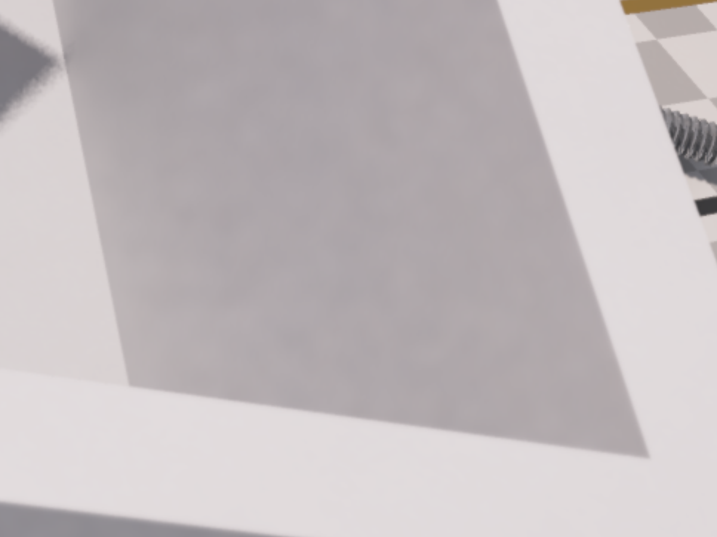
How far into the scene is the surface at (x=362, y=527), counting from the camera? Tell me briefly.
9 inches, roughly.
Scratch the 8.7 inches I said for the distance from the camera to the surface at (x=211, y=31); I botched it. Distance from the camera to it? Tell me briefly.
Close to 13.2 inches.
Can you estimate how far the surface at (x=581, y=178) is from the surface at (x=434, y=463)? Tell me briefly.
Somewhere around 1.4 inches.
